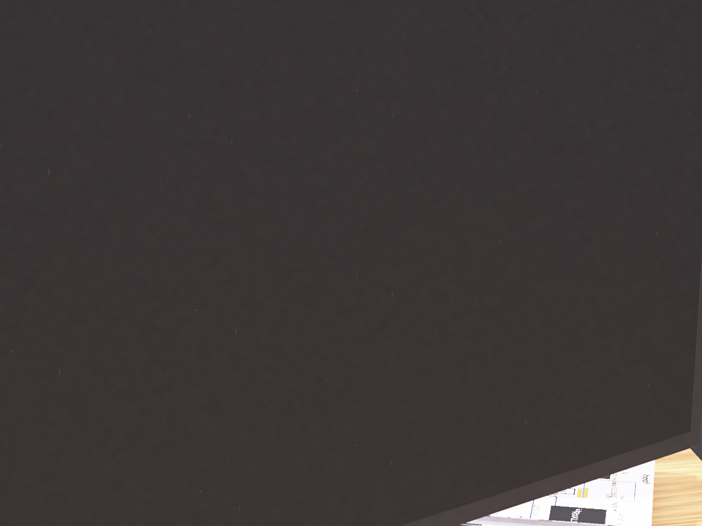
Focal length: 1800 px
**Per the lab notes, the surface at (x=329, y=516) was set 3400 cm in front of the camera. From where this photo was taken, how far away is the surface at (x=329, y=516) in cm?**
3400 cm can't be right. It looks like about 92.4 cm.

